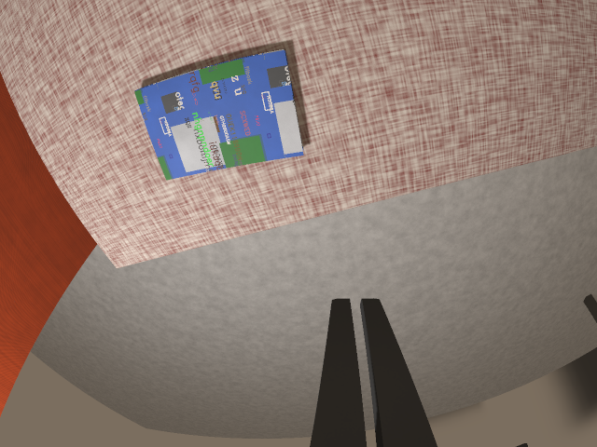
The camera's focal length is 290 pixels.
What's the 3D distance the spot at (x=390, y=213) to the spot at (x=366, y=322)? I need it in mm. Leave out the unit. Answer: 1241
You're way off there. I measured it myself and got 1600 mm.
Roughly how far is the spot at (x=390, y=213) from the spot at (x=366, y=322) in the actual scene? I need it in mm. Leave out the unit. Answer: 1600
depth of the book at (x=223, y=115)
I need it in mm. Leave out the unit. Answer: 390
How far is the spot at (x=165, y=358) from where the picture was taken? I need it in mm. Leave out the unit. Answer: 2763
